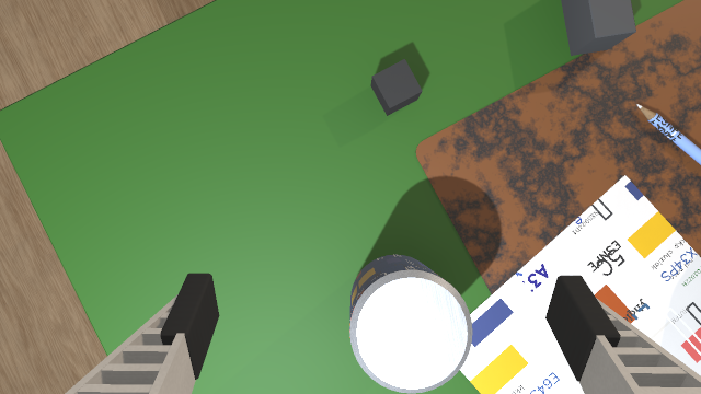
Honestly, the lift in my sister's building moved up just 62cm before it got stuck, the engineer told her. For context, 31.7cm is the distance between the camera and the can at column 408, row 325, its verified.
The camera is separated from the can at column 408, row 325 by 31.7cm.
